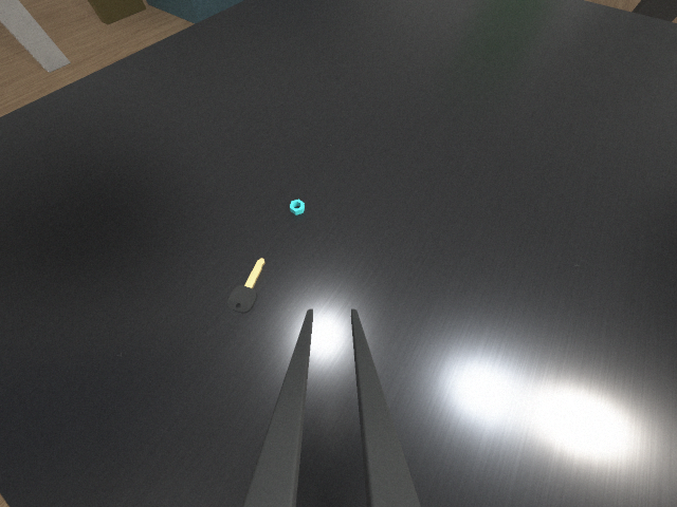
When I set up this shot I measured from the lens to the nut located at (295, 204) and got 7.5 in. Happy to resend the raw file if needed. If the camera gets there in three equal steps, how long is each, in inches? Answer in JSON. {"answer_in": 2.5}
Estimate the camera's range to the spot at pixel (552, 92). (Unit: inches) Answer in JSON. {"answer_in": 10.7}
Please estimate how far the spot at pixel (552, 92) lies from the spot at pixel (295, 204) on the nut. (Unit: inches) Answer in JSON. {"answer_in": 12.6}
